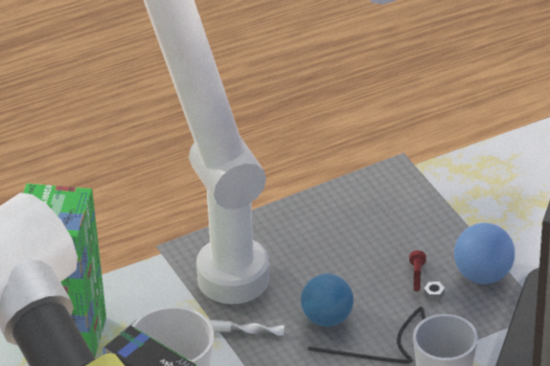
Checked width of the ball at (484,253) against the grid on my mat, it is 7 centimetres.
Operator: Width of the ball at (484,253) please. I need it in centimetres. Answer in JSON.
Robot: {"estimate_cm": 7}
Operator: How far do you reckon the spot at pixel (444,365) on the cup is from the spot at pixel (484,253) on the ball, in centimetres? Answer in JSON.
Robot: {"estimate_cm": 23}
